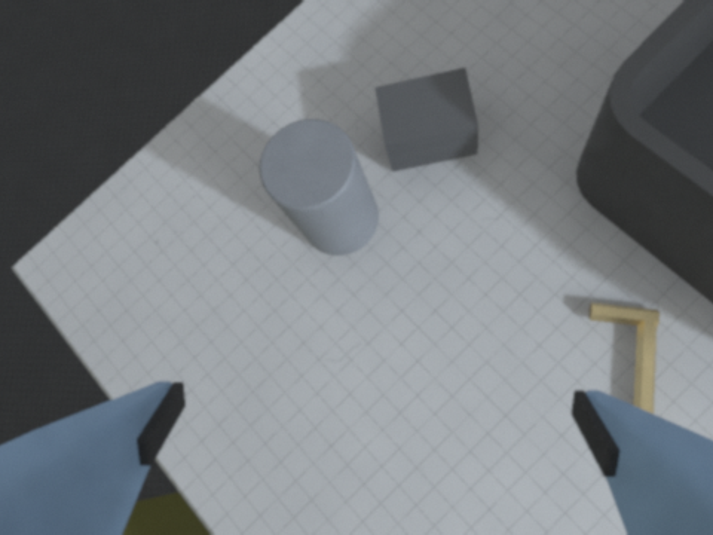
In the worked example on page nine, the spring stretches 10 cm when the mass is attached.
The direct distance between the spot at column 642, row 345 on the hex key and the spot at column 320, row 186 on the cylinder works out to 13.5 cm.
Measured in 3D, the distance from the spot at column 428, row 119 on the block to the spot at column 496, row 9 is 8 cm.
